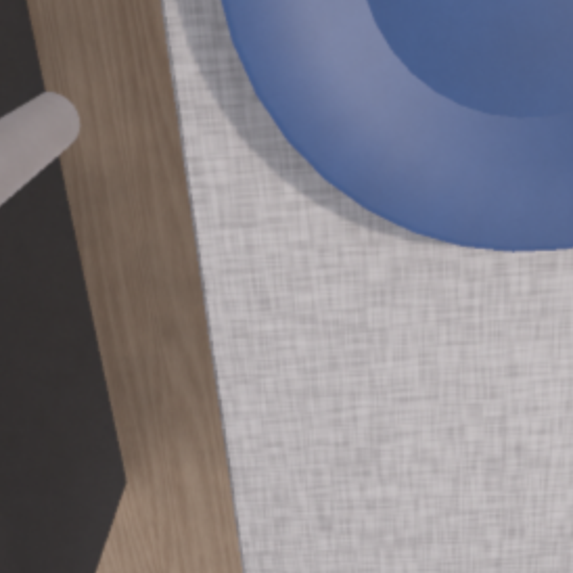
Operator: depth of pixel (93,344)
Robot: 131.7 cm.
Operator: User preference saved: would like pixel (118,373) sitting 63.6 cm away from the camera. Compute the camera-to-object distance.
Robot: 137 cm.
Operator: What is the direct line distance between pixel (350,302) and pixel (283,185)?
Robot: 6.5 cm.
